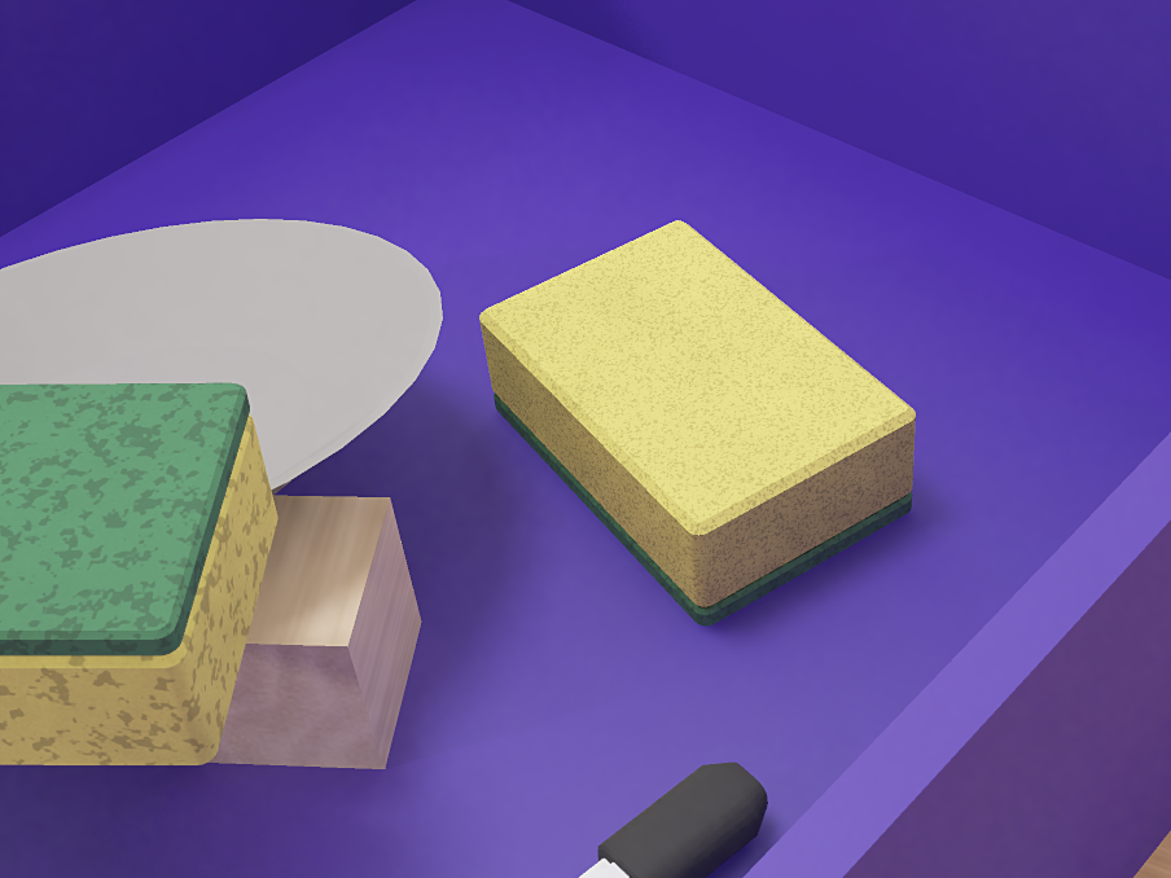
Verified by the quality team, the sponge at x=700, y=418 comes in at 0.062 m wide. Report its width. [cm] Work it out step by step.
Real span ~ 6.2 cm (given)
No estimate is needed, so the answer is 6.2 cm.
